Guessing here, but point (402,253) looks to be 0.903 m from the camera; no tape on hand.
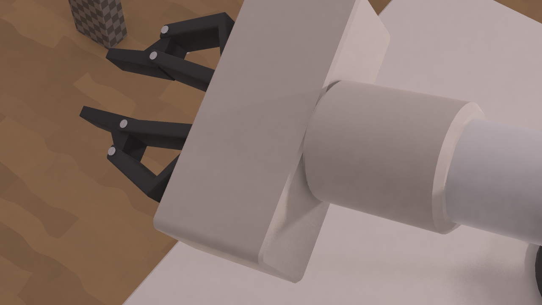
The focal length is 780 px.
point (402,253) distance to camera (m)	0.681
